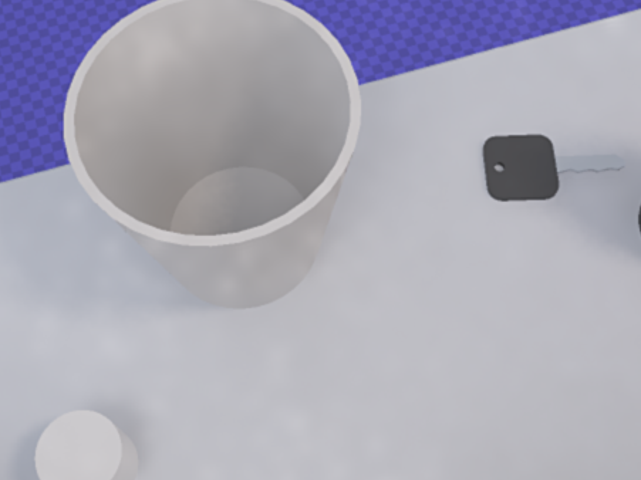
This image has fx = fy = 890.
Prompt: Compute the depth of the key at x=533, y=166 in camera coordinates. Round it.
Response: 35 cm

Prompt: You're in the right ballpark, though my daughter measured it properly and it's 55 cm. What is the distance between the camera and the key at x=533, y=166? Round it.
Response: 55 cm

